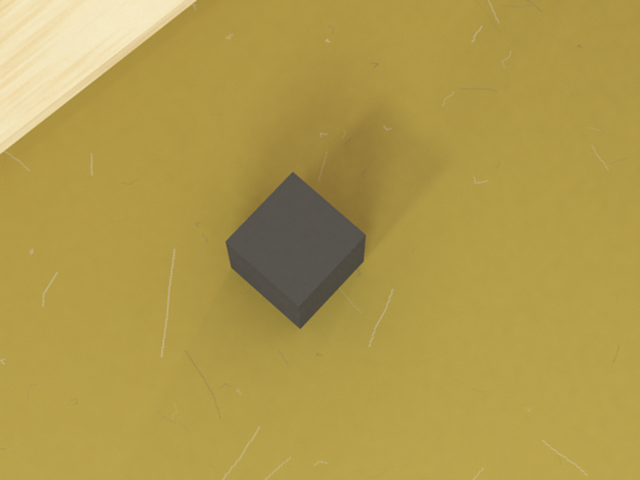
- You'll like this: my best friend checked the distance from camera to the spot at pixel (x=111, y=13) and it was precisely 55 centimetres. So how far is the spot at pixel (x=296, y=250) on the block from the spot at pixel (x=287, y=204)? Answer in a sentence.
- I get 1.5 centimetres.
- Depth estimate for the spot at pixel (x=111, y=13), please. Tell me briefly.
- Depth: 55 centimetres.
